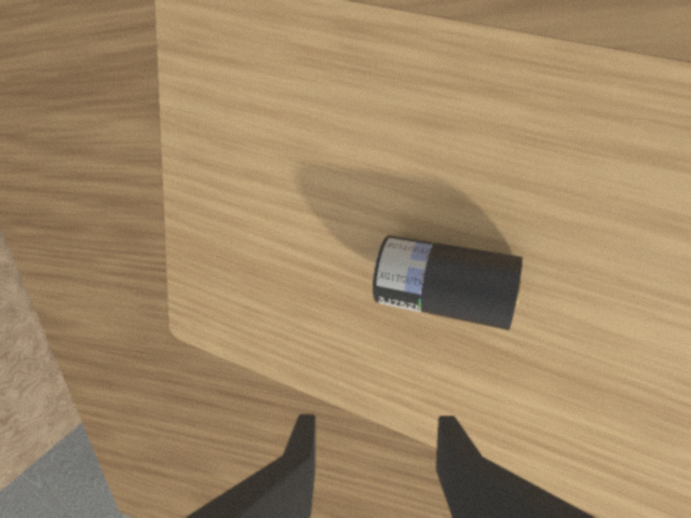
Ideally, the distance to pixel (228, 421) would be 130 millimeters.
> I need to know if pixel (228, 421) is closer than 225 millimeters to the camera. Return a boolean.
false
